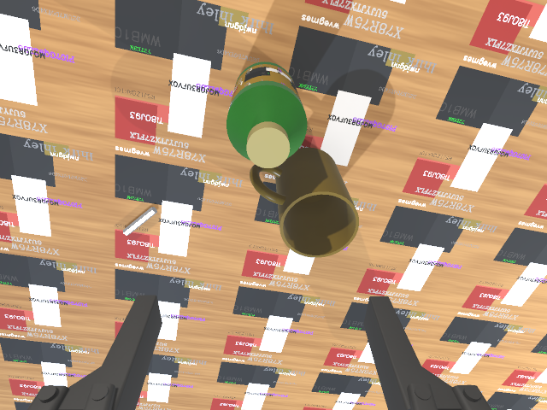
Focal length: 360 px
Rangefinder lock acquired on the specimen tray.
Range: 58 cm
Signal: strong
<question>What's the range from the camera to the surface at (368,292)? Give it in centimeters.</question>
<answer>53.4</answer>
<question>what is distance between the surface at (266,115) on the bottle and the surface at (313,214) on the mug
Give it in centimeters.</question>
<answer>18.9</answer>
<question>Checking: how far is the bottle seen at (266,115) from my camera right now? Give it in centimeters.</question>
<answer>25.8</answer>
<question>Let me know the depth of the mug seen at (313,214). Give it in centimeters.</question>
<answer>42.3</answer>
